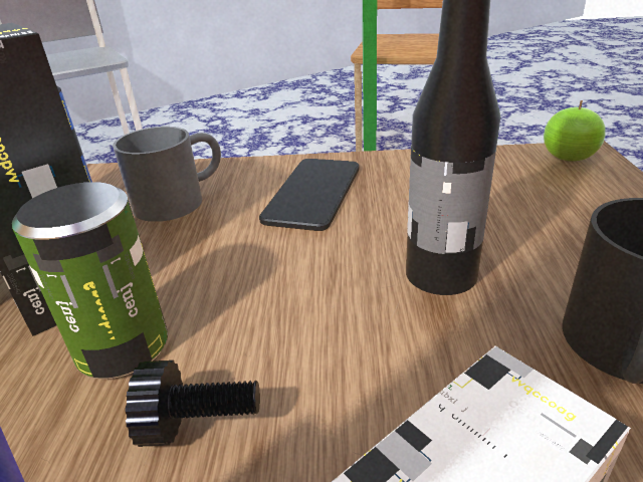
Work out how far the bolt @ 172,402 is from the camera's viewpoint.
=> 28.7 cm
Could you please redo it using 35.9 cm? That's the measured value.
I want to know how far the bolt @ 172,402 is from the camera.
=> 35.9 cm
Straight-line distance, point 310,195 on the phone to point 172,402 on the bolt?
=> 37.5 cm
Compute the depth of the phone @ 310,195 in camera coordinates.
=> 67.6 cm
